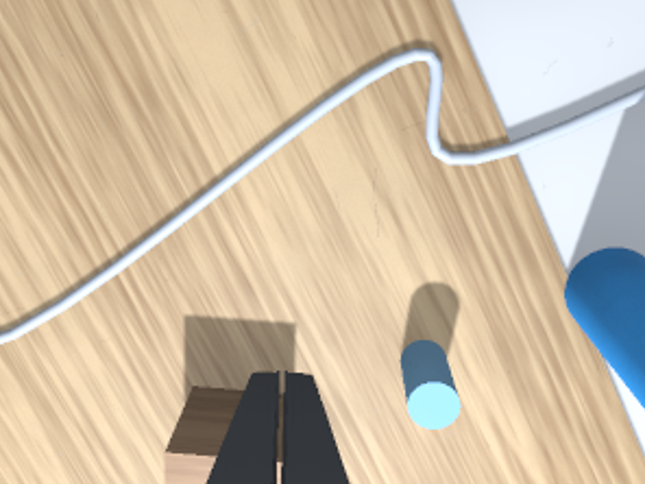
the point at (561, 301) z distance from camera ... 25 centimetres
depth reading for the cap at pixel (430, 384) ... 23 centimetres
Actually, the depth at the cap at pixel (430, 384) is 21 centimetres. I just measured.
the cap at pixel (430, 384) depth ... 21 centimetres
